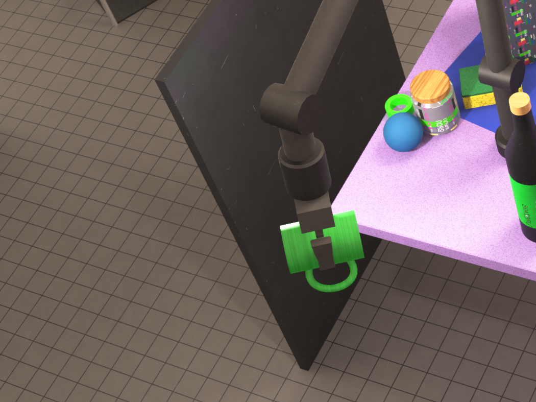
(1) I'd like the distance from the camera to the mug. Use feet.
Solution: 5.9 ft
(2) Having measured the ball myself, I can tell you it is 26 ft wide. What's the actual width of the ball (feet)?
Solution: That 26 ft doesn't fit this picture. I'd estimate 0.2 ft.
